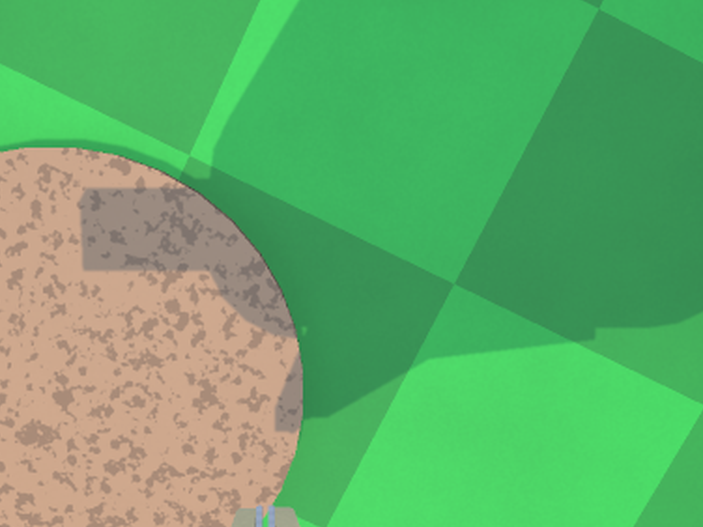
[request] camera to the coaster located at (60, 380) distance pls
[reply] Approximately 128 mm.
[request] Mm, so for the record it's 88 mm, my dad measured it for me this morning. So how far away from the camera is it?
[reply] 88 mm.
